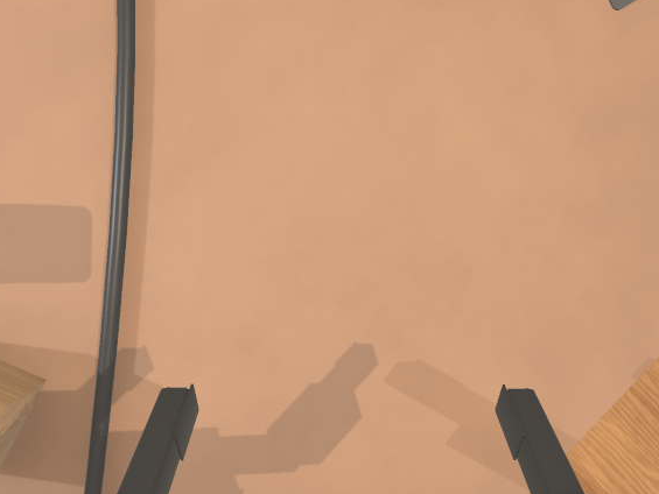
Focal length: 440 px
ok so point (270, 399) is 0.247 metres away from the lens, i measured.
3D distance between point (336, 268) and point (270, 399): 0.082 metres
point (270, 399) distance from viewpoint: 0.247 metres
